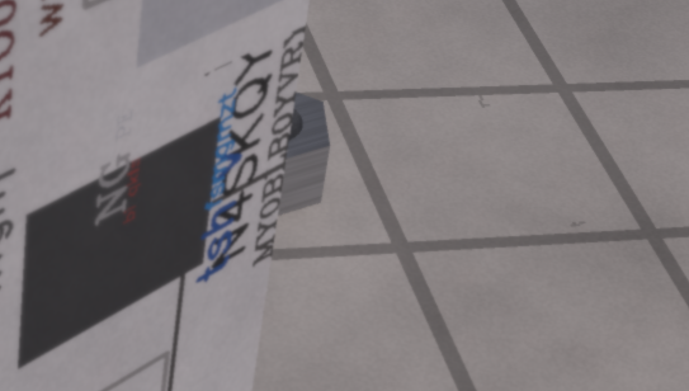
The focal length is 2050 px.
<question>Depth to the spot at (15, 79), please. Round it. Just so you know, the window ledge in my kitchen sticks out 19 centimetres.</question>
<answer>23 centimetres</answer>
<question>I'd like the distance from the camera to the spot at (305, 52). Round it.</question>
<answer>44 centimetres</answer>
